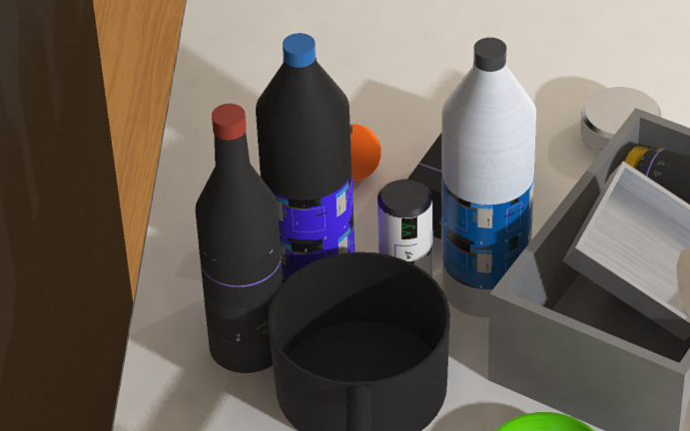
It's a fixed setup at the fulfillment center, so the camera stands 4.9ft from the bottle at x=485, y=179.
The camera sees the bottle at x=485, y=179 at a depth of 4.9ft.
